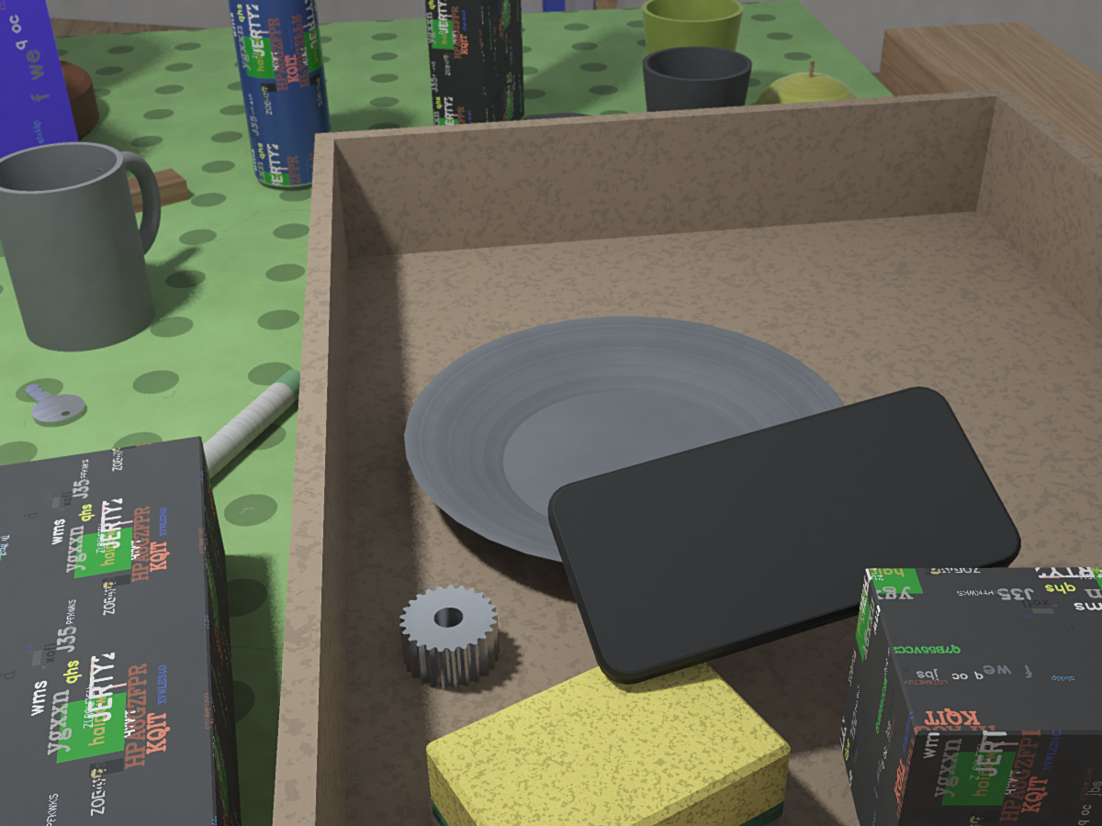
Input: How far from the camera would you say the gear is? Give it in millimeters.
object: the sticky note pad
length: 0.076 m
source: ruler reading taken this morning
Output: 441mm.
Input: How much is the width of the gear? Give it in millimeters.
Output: 33mm.
